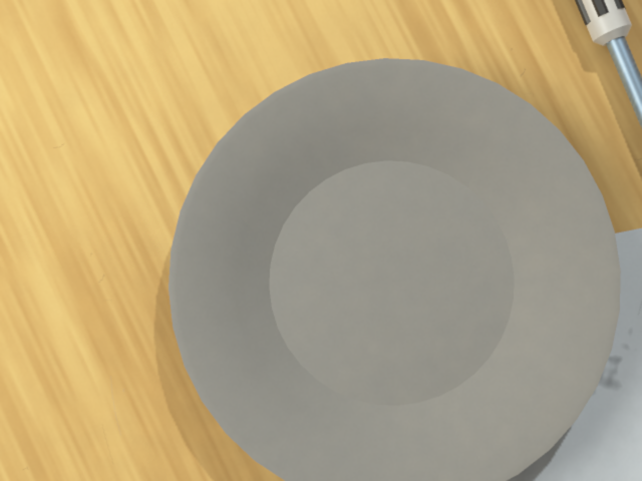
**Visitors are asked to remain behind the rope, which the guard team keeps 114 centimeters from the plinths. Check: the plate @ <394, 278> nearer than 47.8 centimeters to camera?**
Yes

